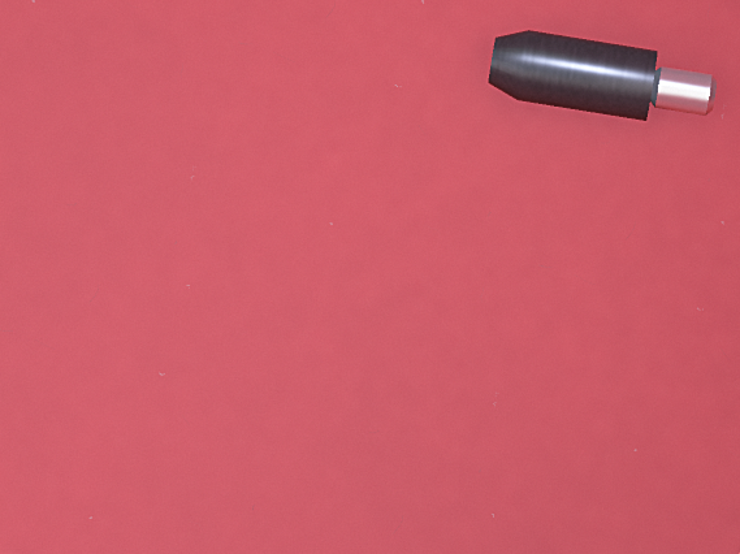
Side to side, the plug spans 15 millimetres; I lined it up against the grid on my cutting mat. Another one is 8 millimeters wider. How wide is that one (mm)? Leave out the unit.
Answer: 23
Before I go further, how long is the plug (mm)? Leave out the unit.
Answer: 49
